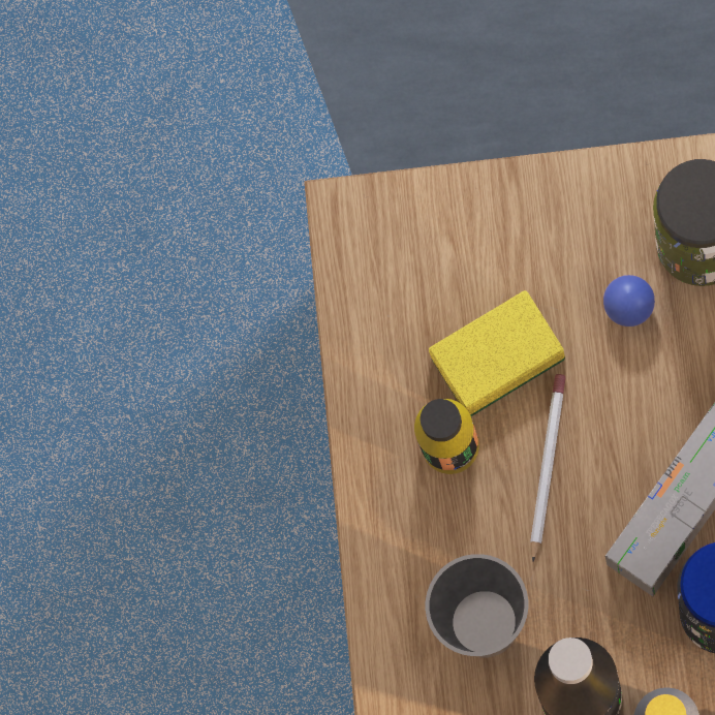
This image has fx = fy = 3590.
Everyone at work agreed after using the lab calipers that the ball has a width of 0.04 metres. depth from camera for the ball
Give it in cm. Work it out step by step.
True size = 4.0 cm (as stated)
Edges: (603, 300), (654, 300)
Size in pixels = 654 - 603 = 51 px
Distance = focal length × true size / size in pixels = 3590 × 4.0 / 51 = 281.6 cm
